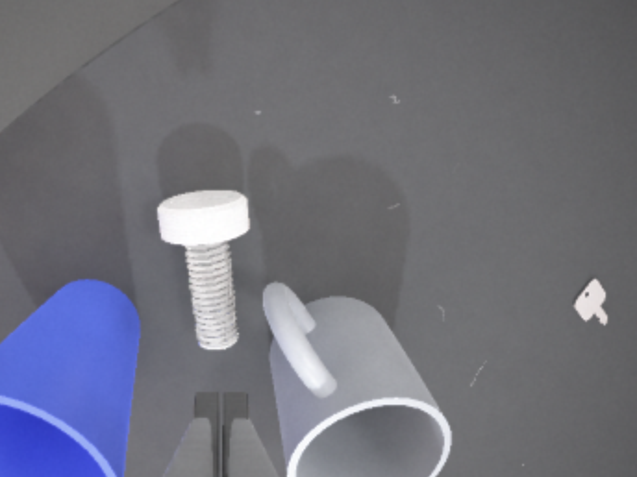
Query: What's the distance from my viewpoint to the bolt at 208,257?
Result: 186 mm
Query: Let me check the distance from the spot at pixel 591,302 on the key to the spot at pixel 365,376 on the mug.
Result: 195 mm
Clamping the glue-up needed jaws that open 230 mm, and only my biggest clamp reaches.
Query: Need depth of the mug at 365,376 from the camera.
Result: 168 mm
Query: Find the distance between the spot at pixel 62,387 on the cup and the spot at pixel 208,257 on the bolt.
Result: 84 mm
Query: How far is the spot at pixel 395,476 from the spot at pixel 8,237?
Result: 221 mm
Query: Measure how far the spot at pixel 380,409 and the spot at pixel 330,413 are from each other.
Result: 85 mm
